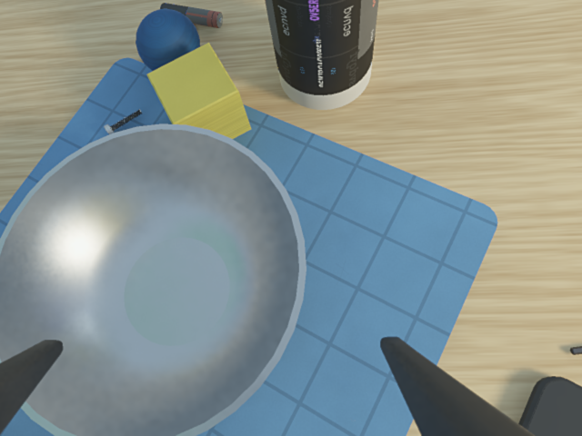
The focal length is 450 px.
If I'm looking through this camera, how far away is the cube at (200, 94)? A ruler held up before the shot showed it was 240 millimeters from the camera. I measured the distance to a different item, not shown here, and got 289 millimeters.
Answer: 240 millimeters.
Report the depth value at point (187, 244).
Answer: Approximately 248 millimeters.
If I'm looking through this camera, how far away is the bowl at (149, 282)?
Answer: Approximately 243 millimeters.
